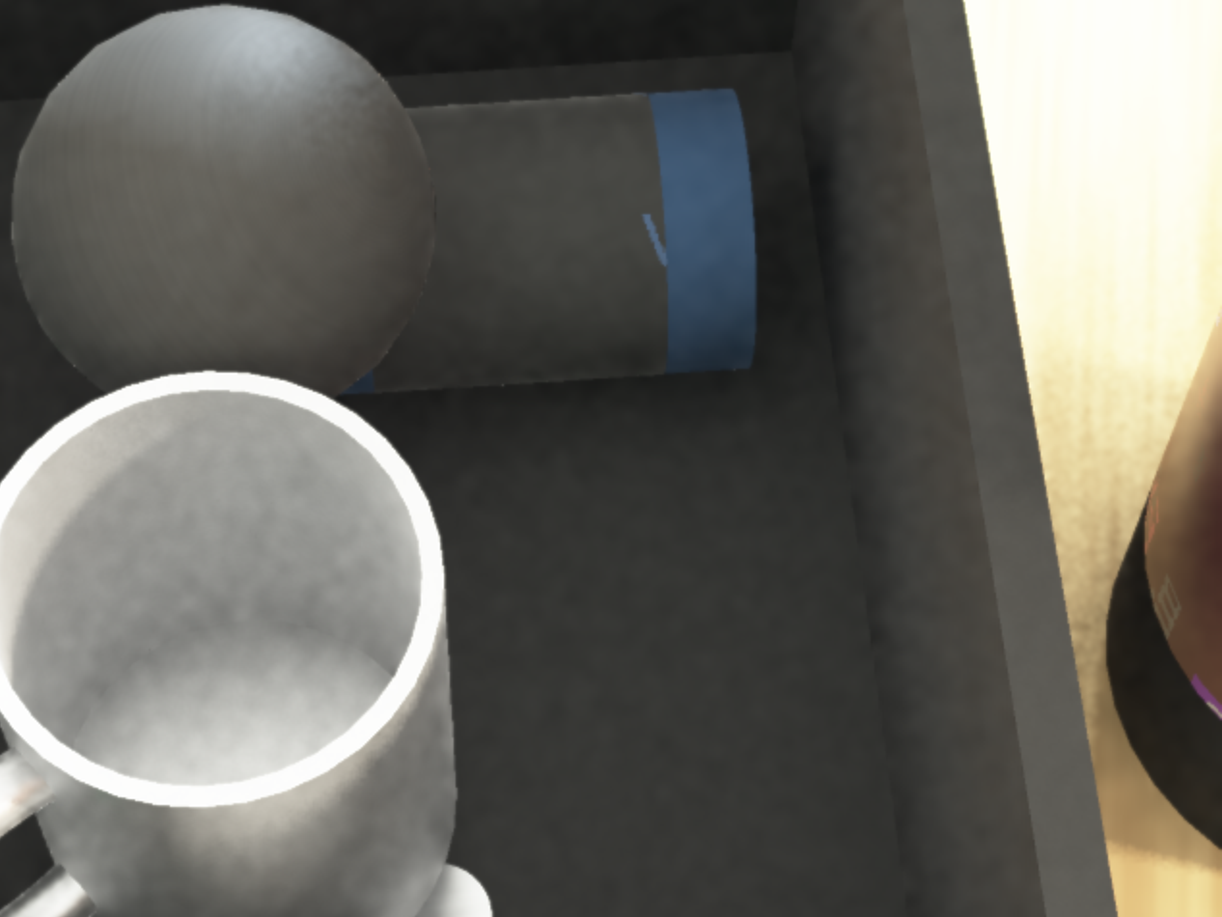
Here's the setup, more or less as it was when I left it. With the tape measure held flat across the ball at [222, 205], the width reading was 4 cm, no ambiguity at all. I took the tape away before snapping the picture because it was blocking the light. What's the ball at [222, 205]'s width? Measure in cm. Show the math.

Real size ≈ 4.0 cm (as stated)
So the width is 4.0 cm.
